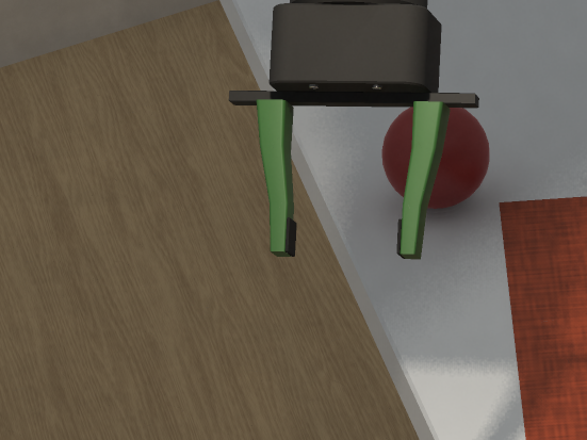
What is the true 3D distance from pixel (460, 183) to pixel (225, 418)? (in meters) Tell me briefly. I get 1.72m.
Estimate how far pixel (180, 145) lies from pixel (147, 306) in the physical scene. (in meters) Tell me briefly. 0.36m or so.
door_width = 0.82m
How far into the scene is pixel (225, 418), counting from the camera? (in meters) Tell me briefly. 4.73m or so.
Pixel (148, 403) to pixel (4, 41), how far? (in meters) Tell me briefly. Roughly 0.81m in a straight line.
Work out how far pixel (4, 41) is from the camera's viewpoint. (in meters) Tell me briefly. It's about 5.47m away.
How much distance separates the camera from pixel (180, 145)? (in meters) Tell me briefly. Approximately 5.27m.
